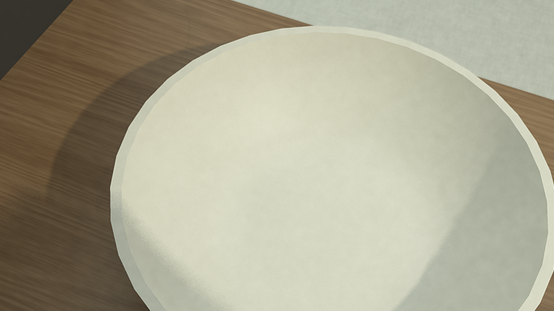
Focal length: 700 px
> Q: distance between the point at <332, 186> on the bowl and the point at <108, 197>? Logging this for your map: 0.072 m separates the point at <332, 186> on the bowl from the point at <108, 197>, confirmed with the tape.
0.072 m
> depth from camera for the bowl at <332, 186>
0.226 m
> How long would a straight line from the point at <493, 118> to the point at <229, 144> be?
0.083 m
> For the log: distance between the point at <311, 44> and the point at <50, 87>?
0.096 m
